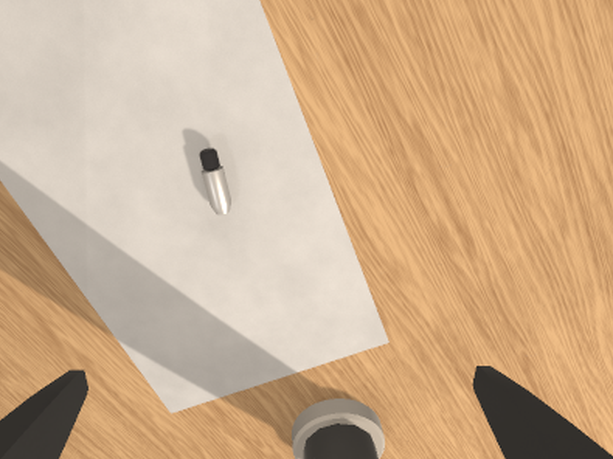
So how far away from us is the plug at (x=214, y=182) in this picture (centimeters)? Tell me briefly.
It's about 29.3 cm away.
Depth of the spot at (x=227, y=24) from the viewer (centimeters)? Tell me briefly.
The depth is 26.9 cm.
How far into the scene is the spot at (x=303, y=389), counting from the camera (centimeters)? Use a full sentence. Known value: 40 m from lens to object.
Roughly 39.6 cm. The 40 m figure must have the wrong number or unit.
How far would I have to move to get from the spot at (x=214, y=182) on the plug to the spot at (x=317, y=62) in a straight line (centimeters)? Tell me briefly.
Approximately 10.4 cm.
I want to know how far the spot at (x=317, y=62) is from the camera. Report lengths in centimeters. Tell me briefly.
Roughly 28.3 cm.
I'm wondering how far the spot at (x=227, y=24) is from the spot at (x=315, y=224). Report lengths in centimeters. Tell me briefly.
Around 14.9 cm.
